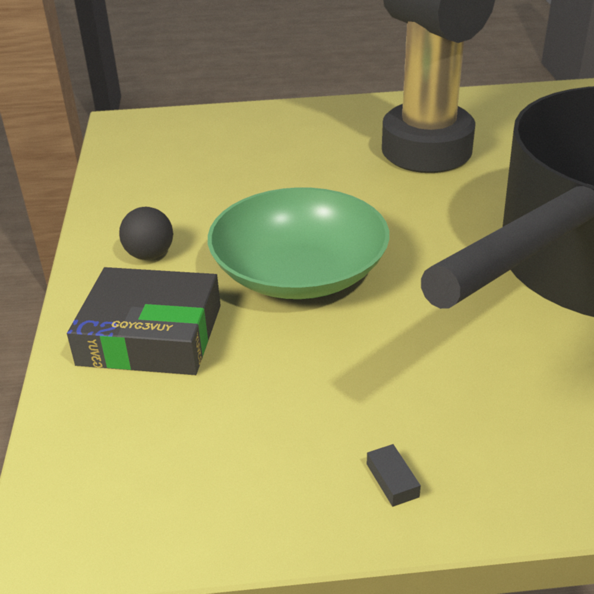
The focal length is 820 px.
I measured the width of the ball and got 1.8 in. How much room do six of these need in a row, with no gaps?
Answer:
It works out to 10.8 in.
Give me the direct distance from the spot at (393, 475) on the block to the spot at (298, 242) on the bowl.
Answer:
I get 11 in.
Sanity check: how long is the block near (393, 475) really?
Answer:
1.5 in end to end.
